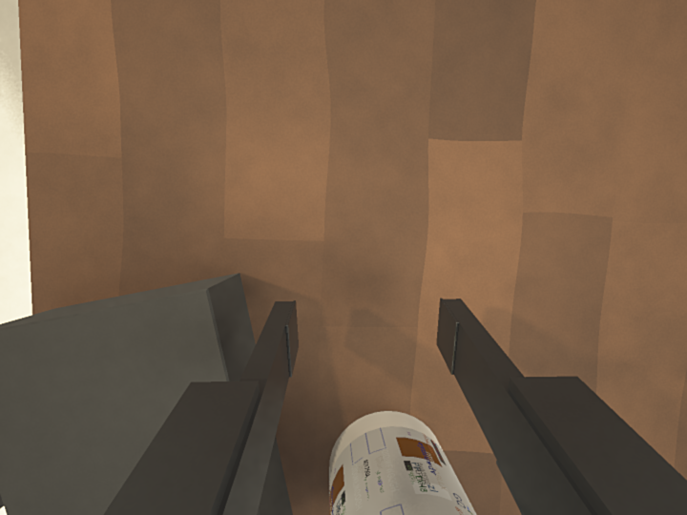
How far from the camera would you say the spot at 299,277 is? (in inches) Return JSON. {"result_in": 7.1}
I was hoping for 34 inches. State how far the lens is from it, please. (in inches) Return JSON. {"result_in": 7.1}
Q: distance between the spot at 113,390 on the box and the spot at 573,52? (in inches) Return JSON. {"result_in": 10.7}
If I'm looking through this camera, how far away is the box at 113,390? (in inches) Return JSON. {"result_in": 5.1}
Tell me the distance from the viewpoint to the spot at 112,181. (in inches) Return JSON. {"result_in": 6.7}
